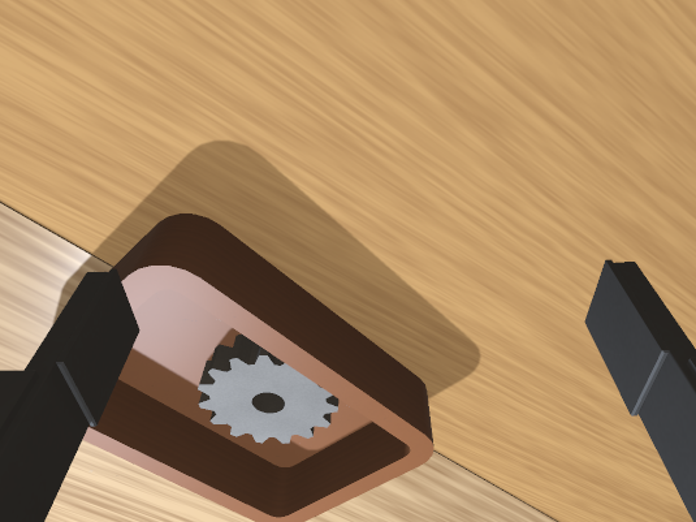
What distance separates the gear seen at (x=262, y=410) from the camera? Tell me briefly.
The camera depth at the gear seen at (x=262, y=410) is 7.2in.
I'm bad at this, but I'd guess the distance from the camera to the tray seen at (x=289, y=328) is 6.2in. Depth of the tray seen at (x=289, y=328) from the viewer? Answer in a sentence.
Relative to the camera, the tray seen at (x=289, y=328) sits at a depth of 5.9in.
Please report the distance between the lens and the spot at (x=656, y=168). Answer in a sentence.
The distance from the camera to the spot at (x=656, y=168) is 5.5in.
